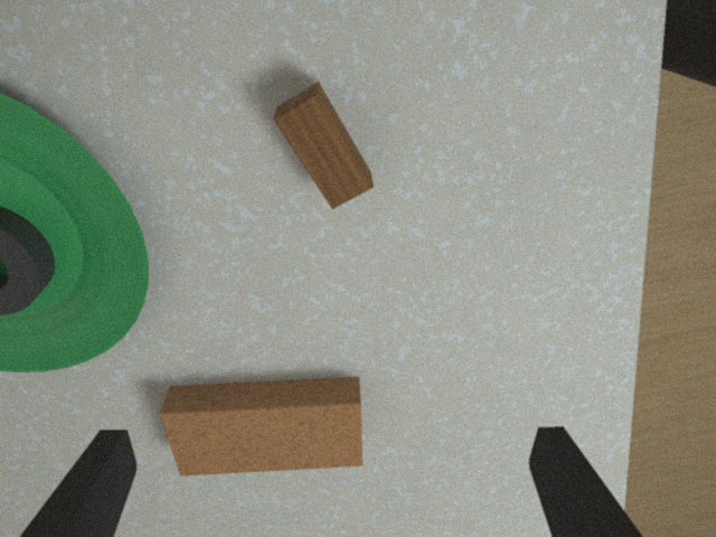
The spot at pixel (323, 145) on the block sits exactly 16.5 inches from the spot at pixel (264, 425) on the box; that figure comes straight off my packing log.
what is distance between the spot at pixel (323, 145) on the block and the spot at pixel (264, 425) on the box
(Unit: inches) 16.5
